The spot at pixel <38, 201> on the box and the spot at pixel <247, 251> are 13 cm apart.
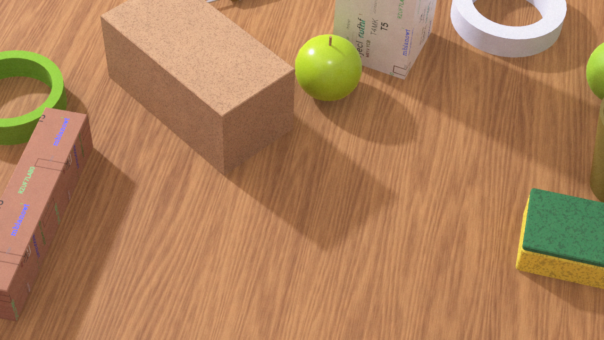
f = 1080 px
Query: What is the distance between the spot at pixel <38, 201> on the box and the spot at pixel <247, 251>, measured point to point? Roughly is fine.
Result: 13 cm
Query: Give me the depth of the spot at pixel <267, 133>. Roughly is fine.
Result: 72 cm
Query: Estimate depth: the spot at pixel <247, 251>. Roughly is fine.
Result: 67 cm
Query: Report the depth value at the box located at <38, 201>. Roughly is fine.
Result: 65 cm
